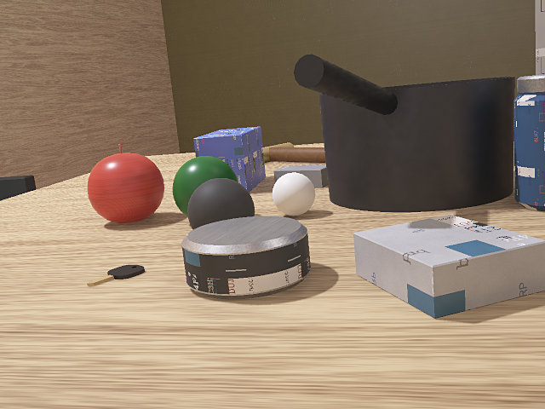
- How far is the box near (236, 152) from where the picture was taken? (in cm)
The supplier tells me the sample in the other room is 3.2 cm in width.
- The distance between the lens and the box near (236, 152) is 71.5 cm.
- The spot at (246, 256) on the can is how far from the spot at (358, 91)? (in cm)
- The straight-line distance between the spot at (246, 256) on the can and the spot at (358, 91) is 16.6 cm.
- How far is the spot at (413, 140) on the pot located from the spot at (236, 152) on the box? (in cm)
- The Euclidean distance from the spot at (413, 140) on the pot to the spot at (236, 152) on the box measures 25.5 cm.
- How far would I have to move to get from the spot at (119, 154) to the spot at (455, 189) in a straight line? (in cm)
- In the real scene, the spot at (119, 154) and the spot at (455, 189) are separated by 33.9 cm, point to point.
